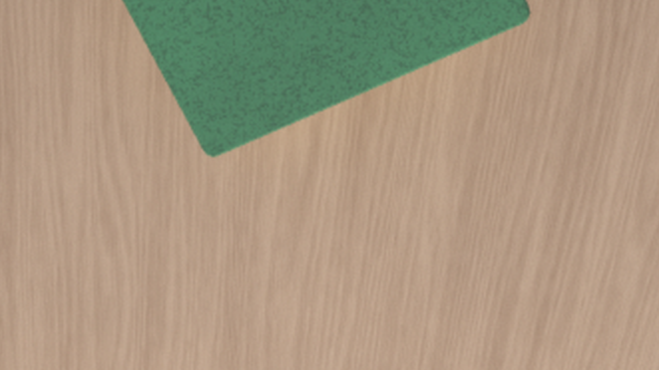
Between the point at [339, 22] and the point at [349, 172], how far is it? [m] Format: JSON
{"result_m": 0.069}

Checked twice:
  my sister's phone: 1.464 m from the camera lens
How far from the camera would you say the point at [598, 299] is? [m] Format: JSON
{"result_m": 0.335}

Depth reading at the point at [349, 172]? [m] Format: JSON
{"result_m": 0.307}

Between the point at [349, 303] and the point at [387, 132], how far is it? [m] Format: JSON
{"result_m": 0.069}

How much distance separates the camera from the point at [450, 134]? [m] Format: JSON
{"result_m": 0.303}

